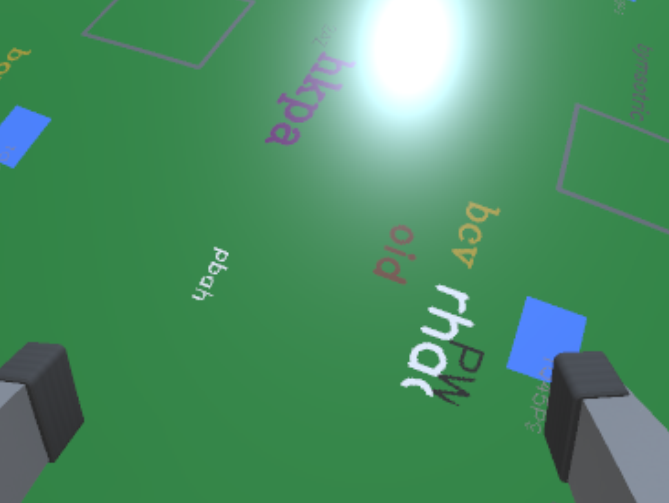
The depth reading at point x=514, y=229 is 188 mm.
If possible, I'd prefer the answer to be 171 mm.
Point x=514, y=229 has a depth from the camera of 188 mm.
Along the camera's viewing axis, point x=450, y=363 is 167 mm out.
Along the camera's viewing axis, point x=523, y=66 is 224 mm out.
